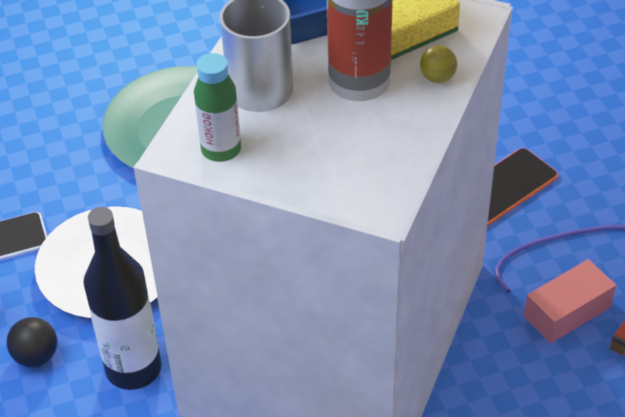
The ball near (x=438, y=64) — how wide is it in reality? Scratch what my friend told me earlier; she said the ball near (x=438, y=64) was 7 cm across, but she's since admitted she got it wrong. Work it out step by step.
Distance from the camera ≈ 138.8 cm
Edges: (425, 51), (451, 77)
Size in the image = √((451 − 425)² + (77 − 51)²) = 37 px
Focal length ≈ 1310 px
True size = distance from the camera × size in the image / focal length = 138.8 × 37 / 1310 = 3.9 cm
